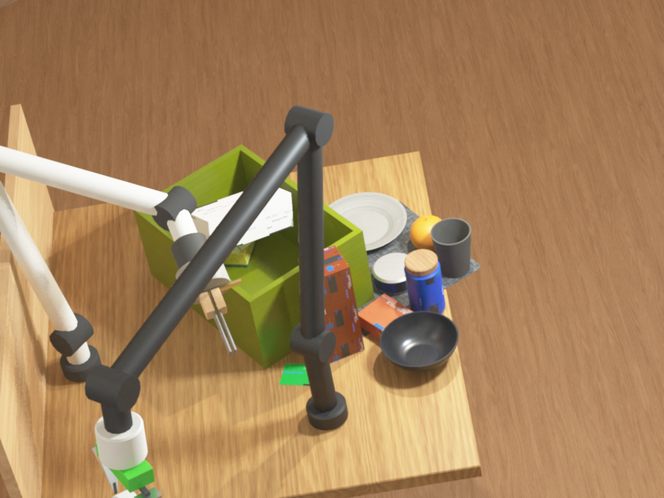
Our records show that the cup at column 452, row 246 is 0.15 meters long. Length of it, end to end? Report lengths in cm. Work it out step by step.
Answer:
True span = 15.0 cm (your figure)
Answer: 15.0 cm
